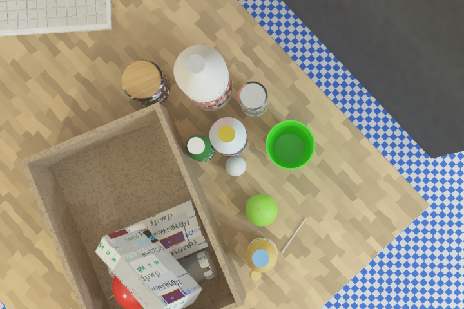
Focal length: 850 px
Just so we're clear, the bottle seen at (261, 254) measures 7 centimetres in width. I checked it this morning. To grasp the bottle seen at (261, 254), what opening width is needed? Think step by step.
Actual span = 7.0 cm, as given
No estimate is needed, so the answer is 7.0 cm.
